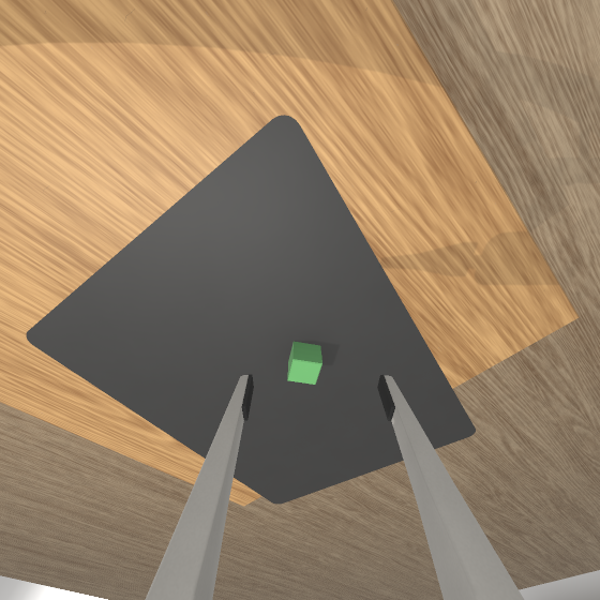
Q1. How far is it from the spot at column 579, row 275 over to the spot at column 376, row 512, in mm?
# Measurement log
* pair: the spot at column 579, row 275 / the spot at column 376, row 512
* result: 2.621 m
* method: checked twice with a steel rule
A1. 2621 millimeters

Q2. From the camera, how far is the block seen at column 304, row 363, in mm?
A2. Approximately 386 millimeters

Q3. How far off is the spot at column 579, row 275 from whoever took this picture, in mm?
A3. Approximately 1349 millimeters

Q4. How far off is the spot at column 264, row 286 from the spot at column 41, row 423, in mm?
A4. Approximately 2533 millimeters

